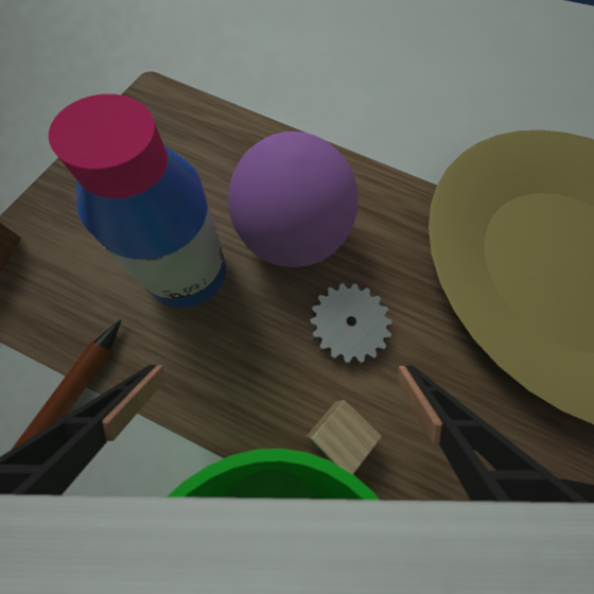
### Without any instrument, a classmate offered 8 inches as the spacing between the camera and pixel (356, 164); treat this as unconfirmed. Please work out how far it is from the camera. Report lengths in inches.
about 9 inches

